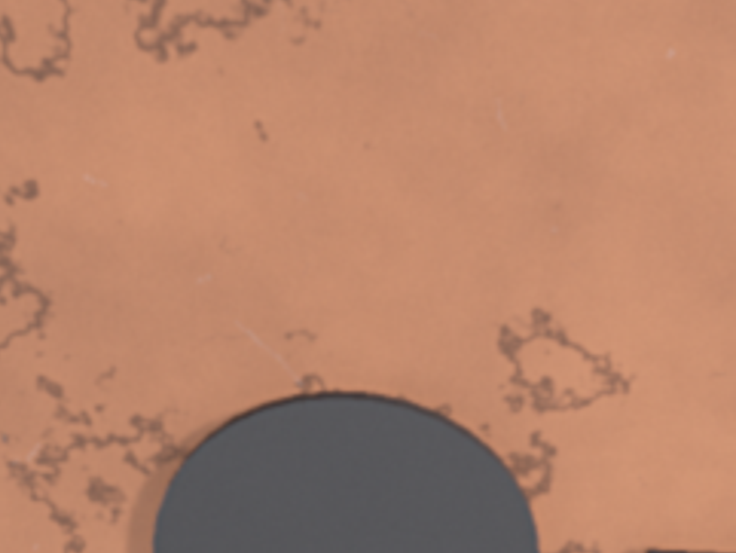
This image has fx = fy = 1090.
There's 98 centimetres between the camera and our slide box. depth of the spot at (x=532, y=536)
The spot at (x=532, y=536) is at a depth of 26.3 centimetres.

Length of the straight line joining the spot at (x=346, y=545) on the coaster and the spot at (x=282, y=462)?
Straight-line distance, the spot at (x=346, y=545) on the coaster to the spot at (x=282, y=462): 2.8 centimetres.

